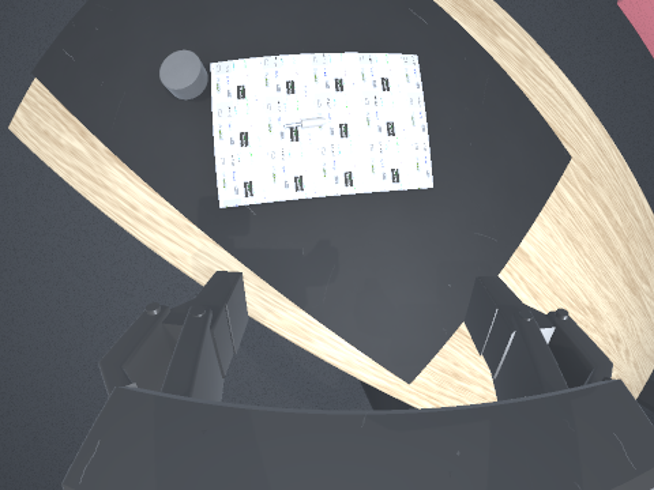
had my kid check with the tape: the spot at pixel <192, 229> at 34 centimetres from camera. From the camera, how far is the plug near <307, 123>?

That's 31.6 centimetres.

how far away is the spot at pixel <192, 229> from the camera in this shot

That's 34 centimetres.

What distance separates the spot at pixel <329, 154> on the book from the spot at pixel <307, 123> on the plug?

It comes to 3.9 centimetres.

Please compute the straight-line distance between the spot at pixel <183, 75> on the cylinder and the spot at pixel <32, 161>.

Straight line: 110.6 centimetres.

